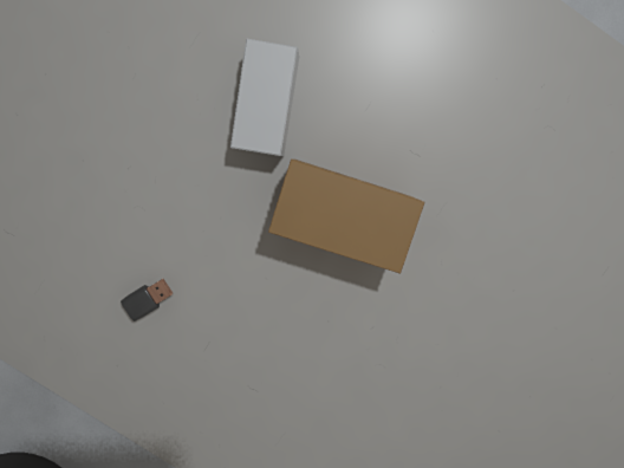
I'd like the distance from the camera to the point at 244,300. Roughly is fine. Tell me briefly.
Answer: Roughly 39 cm from the viewpoint.
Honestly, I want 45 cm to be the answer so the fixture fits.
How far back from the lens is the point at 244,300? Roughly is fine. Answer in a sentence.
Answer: I'd estimate 39 cm.
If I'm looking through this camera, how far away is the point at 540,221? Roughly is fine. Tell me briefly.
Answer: Maybe 38 cm.
